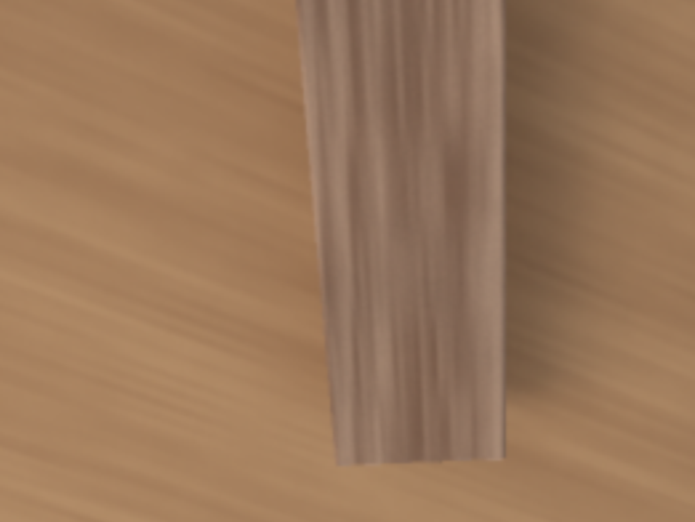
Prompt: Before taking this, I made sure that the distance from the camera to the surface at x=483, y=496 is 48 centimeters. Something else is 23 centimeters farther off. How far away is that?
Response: That comes to 71 centimeters.

